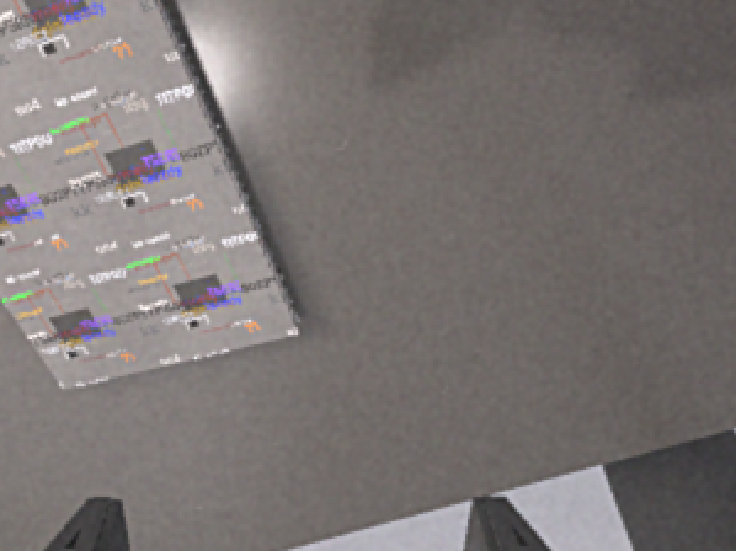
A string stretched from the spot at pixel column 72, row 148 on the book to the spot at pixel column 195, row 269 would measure 6.7 cm.
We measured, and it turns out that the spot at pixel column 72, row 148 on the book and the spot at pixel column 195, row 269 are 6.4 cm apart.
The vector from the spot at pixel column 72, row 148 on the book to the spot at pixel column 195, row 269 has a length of 6.4 cm.
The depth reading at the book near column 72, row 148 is 24.5 cm.
